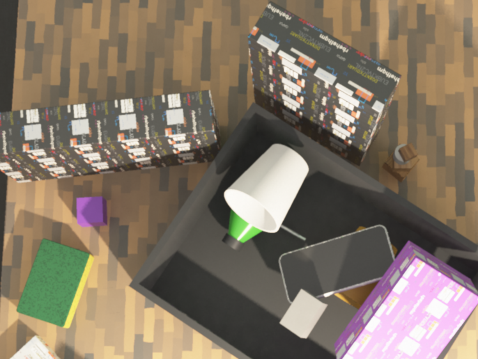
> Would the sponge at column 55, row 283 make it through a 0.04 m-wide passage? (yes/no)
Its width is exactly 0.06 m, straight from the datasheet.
No.
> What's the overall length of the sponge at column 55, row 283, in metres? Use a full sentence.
The longest visible dimension of the sponge at column 55, row 283 is 0.08 m.
